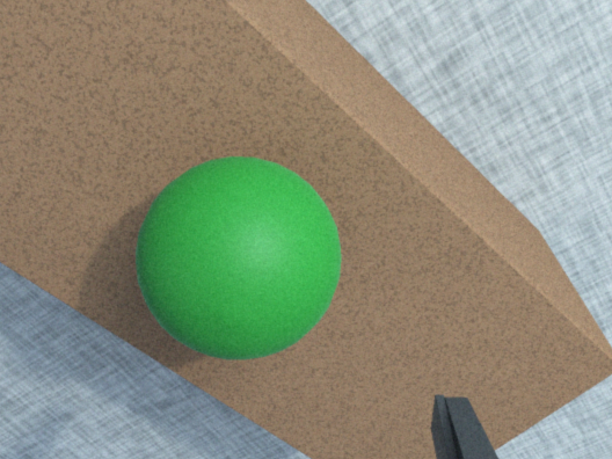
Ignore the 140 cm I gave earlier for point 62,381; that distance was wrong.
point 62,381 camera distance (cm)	30.6
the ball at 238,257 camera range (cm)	12
